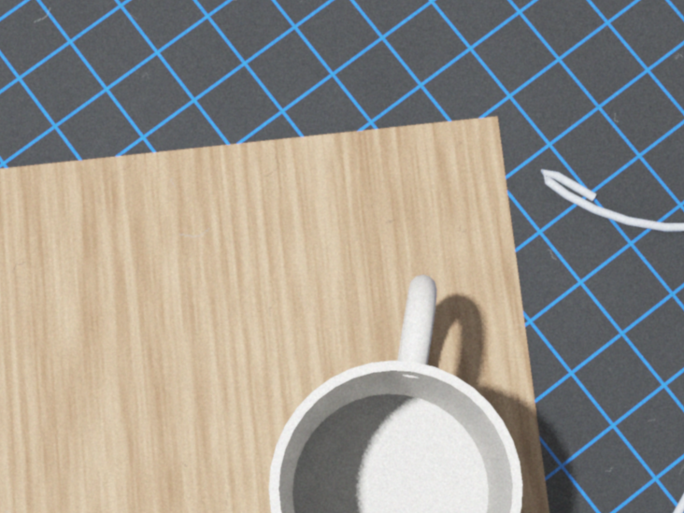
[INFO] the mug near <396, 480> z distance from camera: 21.1 inches
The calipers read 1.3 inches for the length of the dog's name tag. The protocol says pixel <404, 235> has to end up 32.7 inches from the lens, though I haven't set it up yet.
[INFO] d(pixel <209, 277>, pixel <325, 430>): 3.1 inches
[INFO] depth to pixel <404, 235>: 22 inches
